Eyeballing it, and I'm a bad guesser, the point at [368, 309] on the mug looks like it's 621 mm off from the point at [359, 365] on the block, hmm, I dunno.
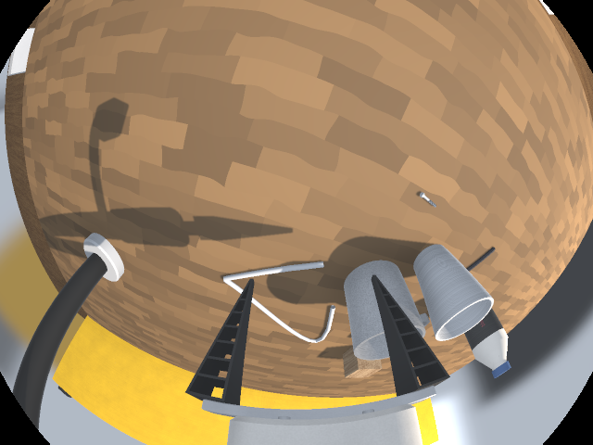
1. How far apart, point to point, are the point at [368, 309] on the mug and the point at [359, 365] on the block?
About 205 mm.
